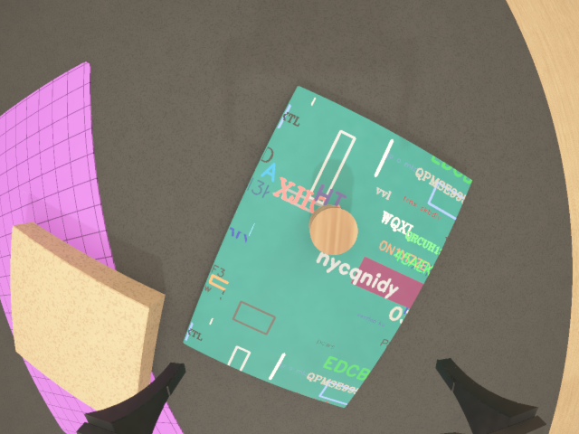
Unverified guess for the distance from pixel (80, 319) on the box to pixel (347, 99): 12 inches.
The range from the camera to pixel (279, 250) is 8.1 inches.
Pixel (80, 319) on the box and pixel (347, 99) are 11 inches apart.
